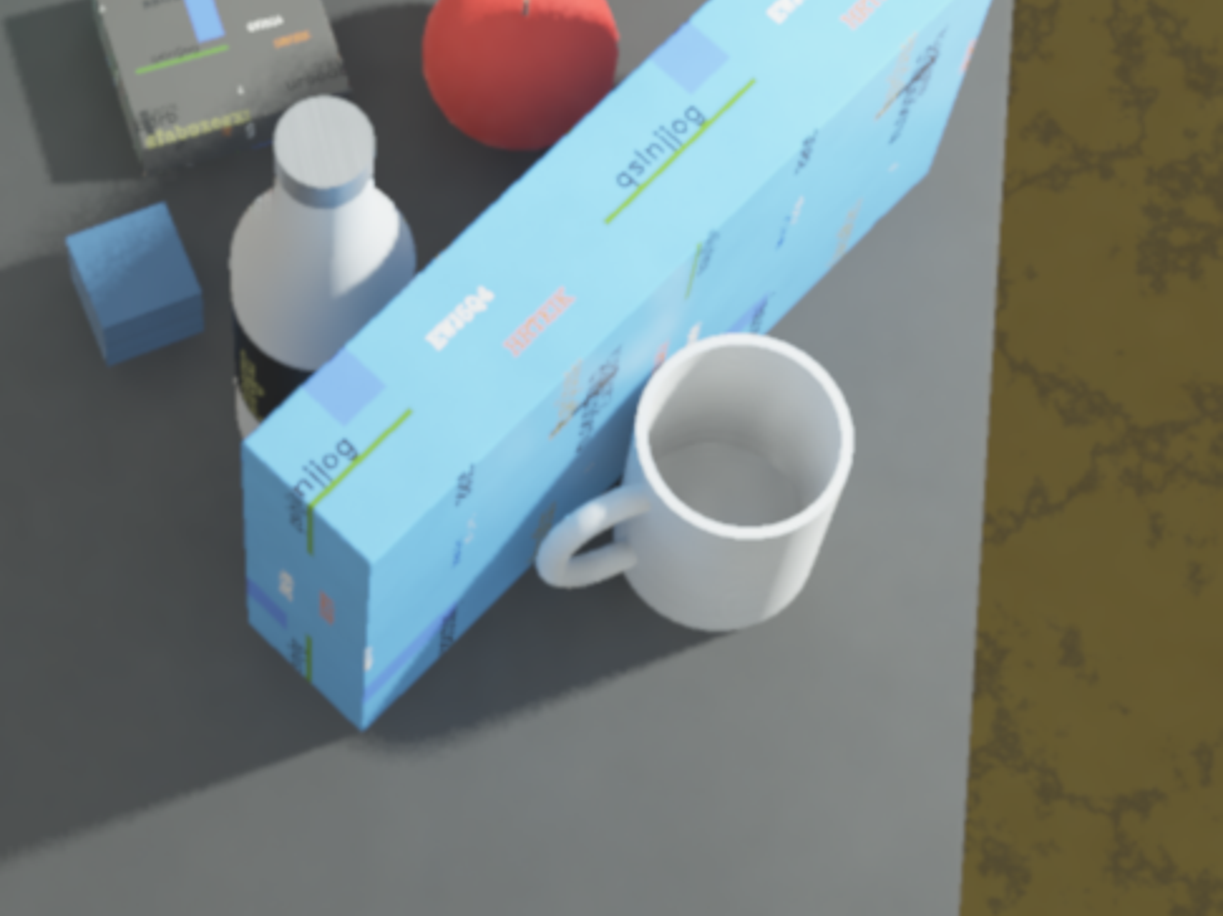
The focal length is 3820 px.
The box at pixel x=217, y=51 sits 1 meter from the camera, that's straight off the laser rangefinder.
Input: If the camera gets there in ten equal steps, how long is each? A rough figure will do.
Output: 0.1 meters
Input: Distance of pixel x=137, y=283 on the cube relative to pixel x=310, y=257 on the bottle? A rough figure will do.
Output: about 0.1 meters
